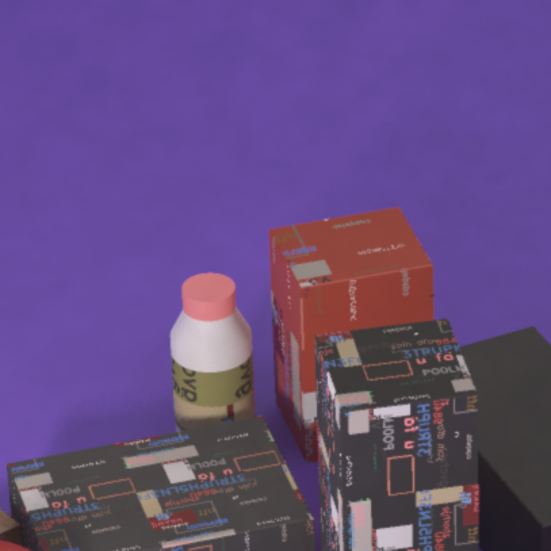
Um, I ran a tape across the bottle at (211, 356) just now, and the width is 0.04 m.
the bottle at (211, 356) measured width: 0.04 m.
